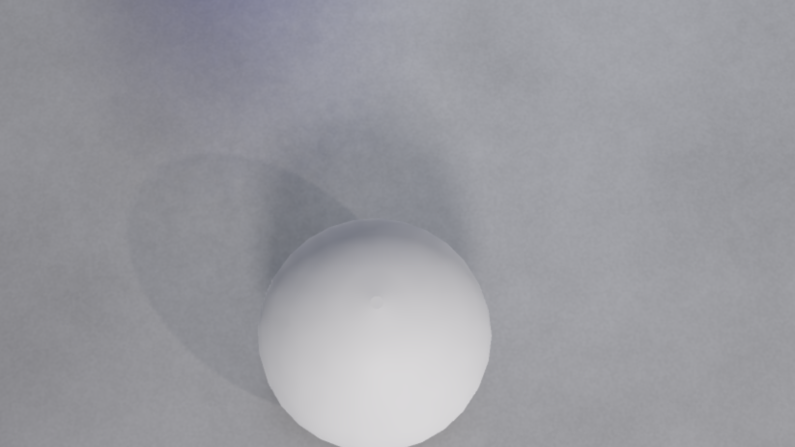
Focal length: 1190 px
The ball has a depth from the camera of 20 centimetres.
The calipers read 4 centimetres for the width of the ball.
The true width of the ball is 4 centimetres.
